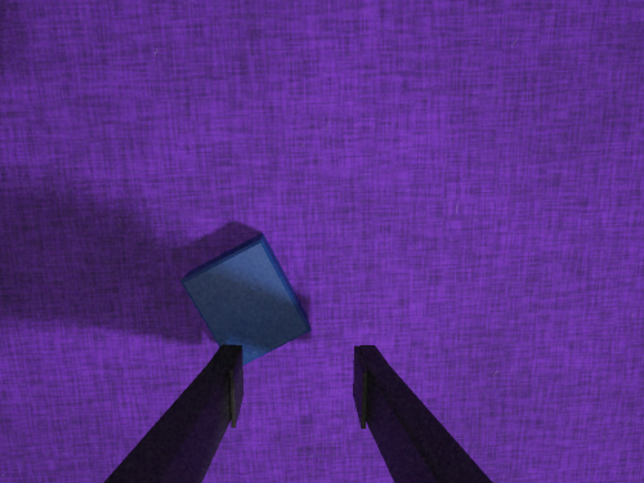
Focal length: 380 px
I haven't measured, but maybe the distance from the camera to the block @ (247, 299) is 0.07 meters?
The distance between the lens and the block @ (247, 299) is 0.16 meters.
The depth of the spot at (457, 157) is 0.19 meters.
